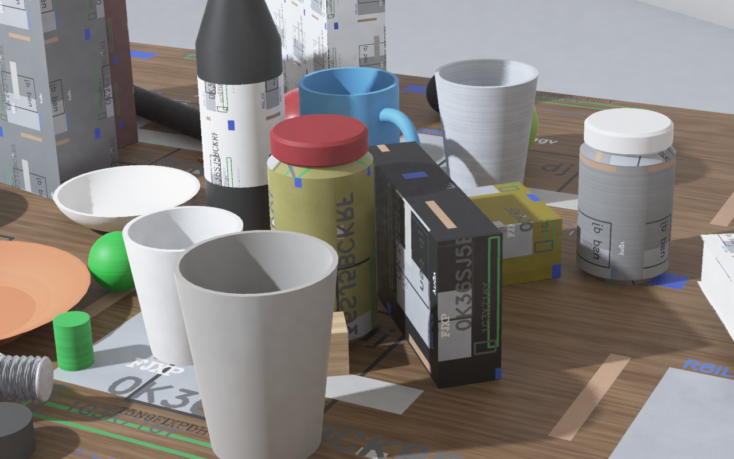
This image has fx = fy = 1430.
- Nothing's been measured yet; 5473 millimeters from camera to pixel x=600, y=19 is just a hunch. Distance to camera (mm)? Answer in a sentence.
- It's about 4557 millimeters away.
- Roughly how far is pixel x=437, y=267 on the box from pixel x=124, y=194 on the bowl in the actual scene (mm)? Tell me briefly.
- roughly 386 millimeters
